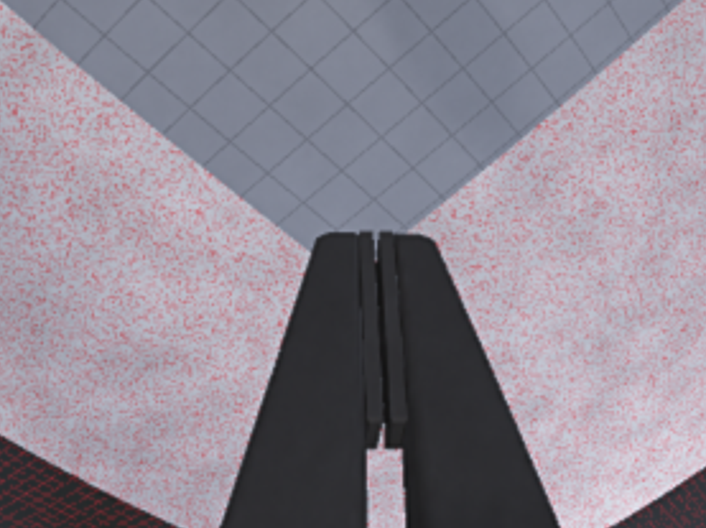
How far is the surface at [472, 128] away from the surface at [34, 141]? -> approx 30 cm
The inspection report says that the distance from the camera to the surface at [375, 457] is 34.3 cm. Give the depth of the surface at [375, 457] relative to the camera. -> 34.3 cm from the camera.
